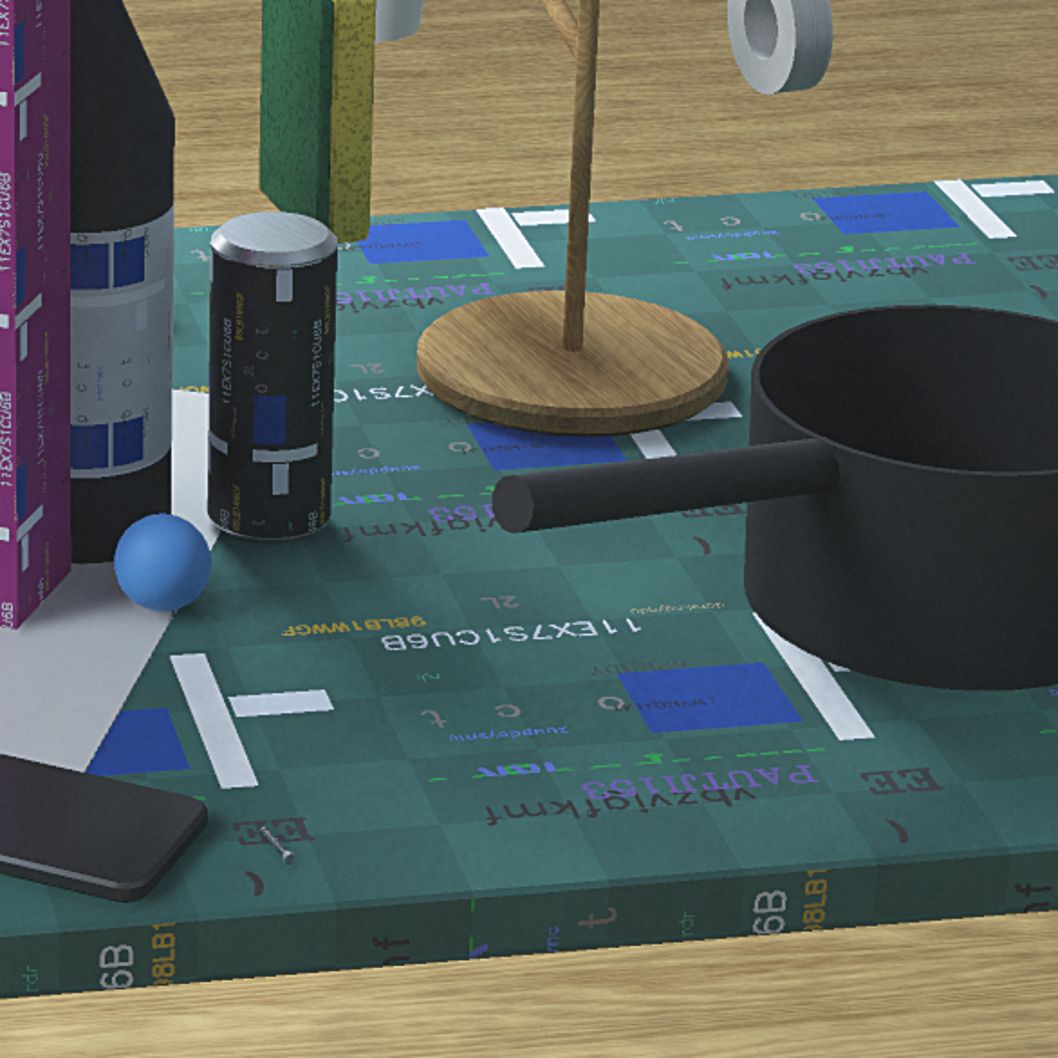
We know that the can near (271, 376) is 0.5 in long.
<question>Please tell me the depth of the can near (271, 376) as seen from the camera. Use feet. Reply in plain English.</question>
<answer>About 5.7 ft.</answer>
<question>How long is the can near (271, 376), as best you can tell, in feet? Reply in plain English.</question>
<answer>About 0.5 ft, going by the photo. Is 0.5 in a typo?</answer>
